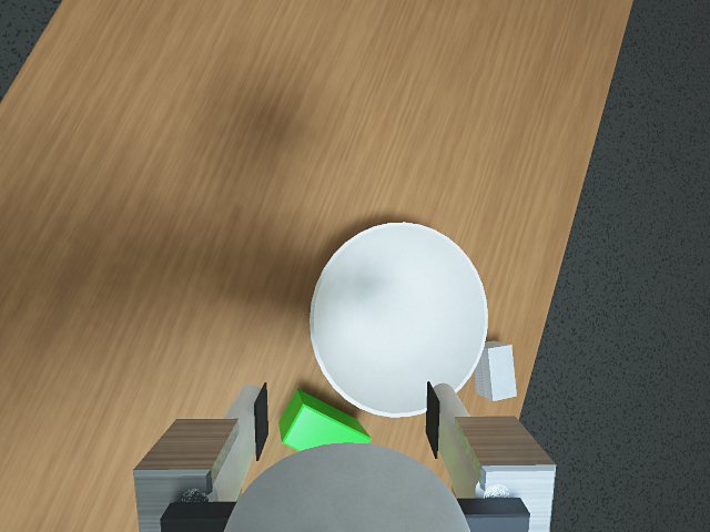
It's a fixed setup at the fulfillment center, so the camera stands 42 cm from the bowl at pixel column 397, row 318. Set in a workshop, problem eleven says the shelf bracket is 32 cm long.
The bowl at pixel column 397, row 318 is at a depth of 42 cm.
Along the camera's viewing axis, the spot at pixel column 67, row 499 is 32.1 cm out.
